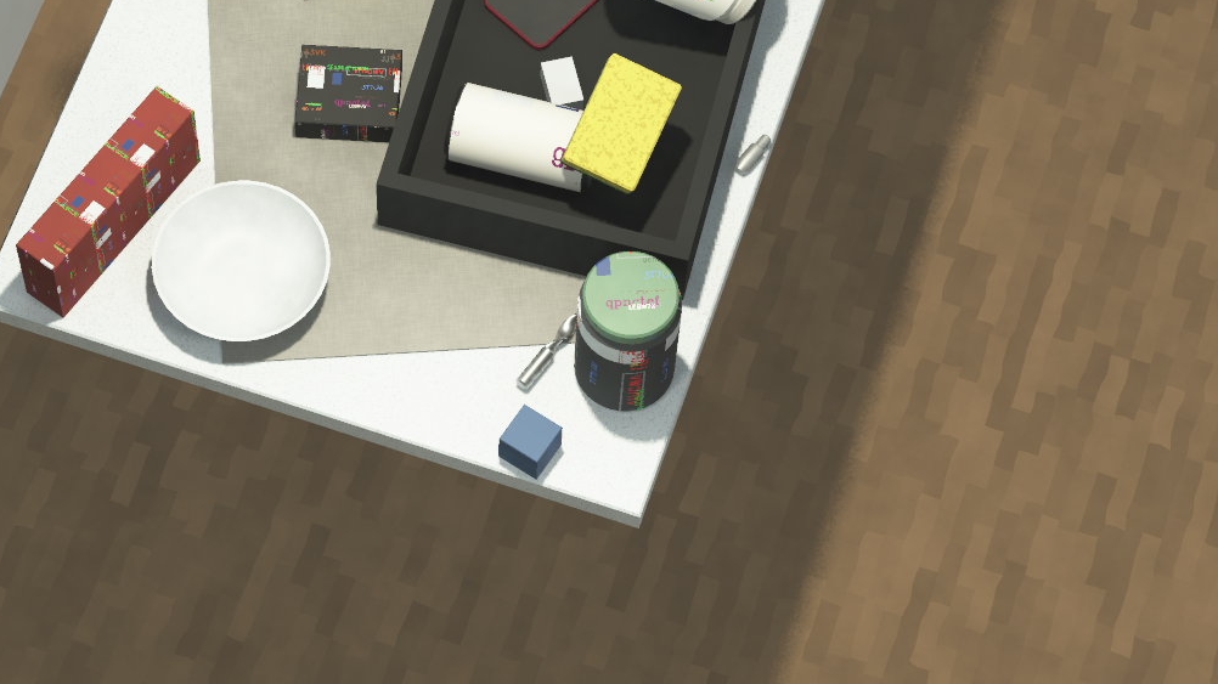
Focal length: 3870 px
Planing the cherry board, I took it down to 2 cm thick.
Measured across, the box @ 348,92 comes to 8 cm.
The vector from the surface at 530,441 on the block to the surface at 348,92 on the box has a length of 35 cm.
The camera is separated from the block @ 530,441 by 308 cm.
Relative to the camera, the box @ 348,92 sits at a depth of 323 cm.
